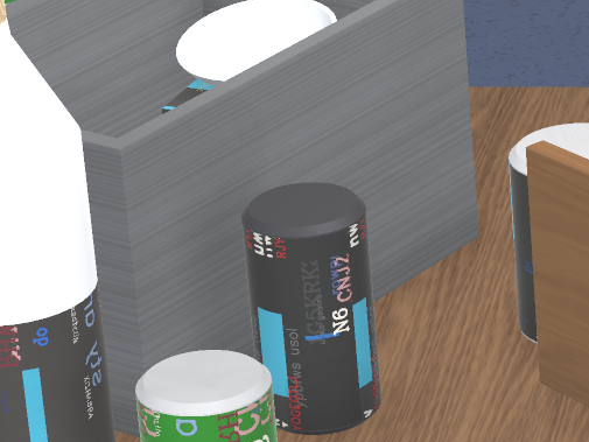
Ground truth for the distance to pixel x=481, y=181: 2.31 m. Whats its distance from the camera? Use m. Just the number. 2.31
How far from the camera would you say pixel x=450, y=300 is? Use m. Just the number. 2.16
